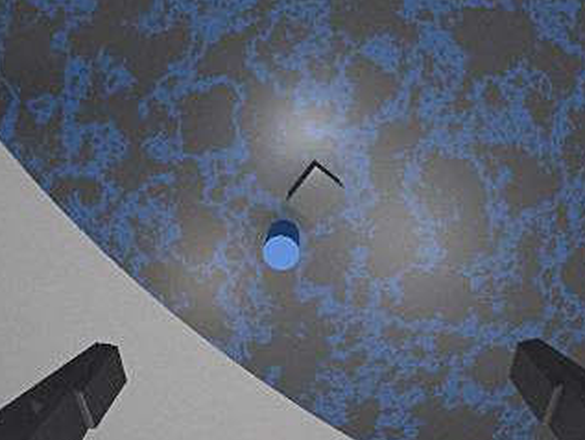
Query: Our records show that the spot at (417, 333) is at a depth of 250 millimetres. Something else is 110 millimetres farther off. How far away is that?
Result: 360 millimetres
